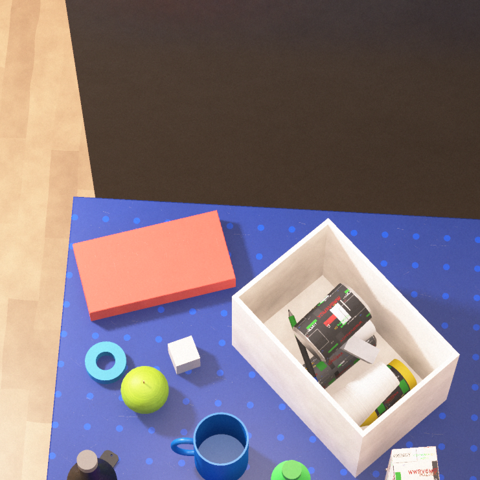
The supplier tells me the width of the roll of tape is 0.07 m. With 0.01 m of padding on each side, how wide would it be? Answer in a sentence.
That would be 0.09 m.
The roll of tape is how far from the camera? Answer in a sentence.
The depth is 3.67 m.
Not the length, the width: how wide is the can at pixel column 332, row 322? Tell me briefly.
0.08 m wide.
